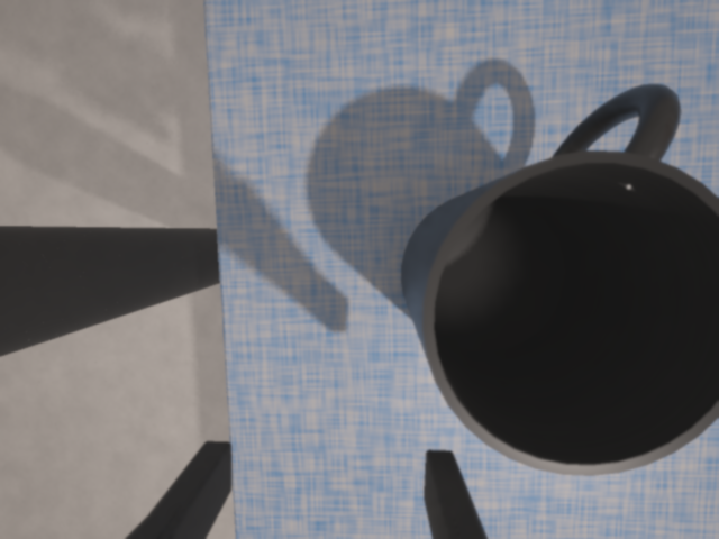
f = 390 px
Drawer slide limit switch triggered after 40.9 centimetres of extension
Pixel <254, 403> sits 21.7 centimetres from the camera.
